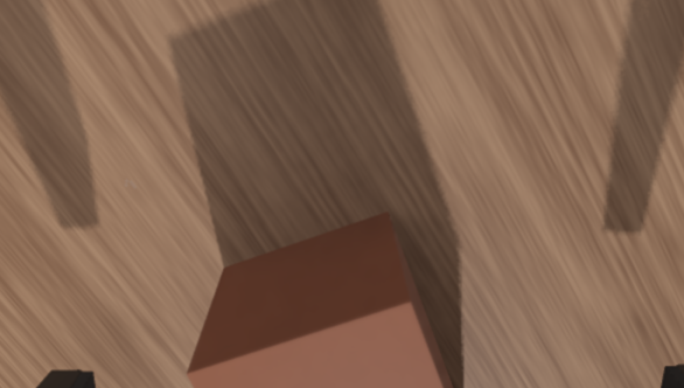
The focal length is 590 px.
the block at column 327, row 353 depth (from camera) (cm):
9.7
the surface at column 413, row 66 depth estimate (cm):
11.8
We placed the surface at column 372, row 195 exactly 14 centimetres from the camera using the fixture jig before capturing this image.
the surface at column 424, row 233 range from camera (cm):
14.4
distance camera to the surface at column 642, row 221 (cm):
14.4
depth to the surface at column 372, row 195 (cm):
14
